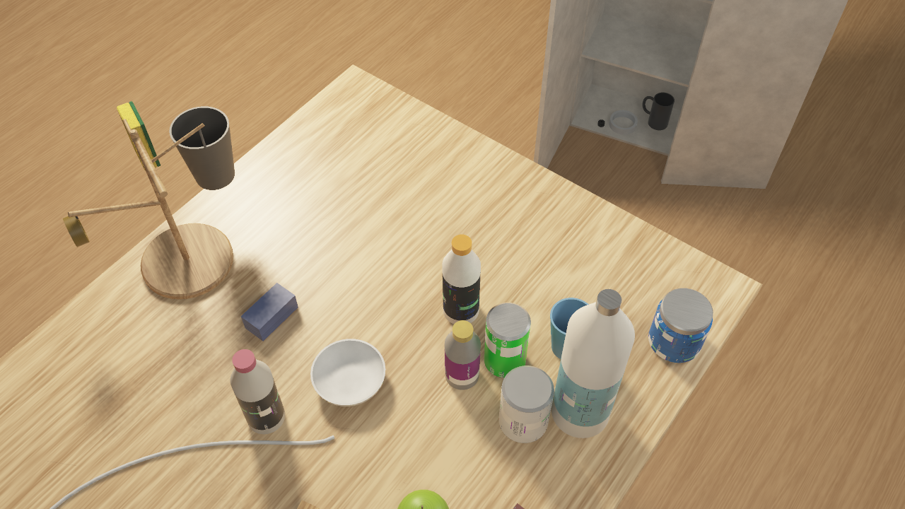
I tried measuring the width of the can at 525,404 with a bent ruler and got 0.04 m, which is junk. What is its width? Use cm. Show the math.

Distance from the camera ≈ 122.5 cm
Edges: (500, 400), (550, 408)
Size in pixels = √((550 − 500)² + (408 − 400)²) = 51 px
Focal length ≈ 880 px
Real size = distance from the camera × size in pixels ÷ focal length = 122.5 × 51 ÷ 880 = 7.1 cm
